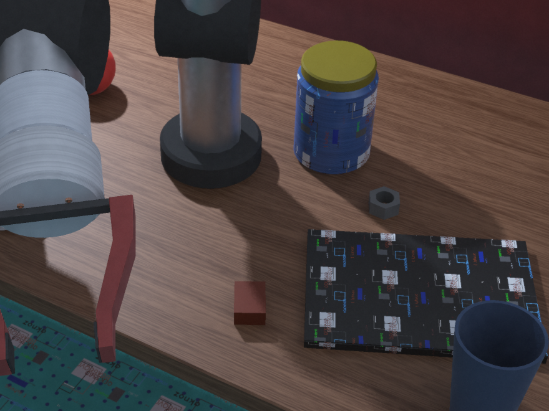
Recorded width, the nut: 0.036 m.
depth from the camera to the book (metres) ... 1.125
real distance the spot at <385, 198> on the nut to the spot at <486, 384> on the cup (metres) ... 0.359
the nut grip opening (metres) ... 0.036
